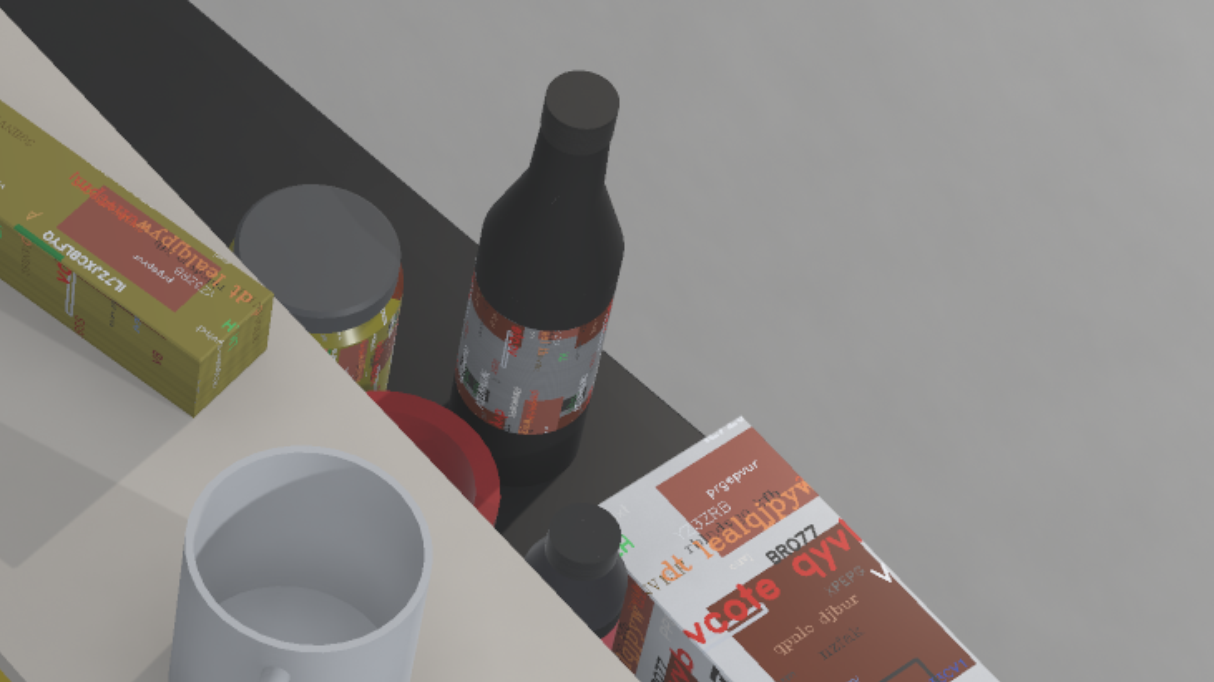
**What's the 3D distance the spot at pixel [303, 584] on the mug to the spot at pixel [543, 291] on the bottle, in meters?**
0.26 metres

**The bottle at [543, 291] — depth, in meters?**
2.03 metres

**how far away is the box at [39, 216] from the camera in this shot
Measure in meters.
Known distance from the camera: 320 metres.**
It looks closer to 1.86 metres, so I'd double-check that 320 metres.

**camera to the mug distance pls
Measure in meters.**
1.82 metres

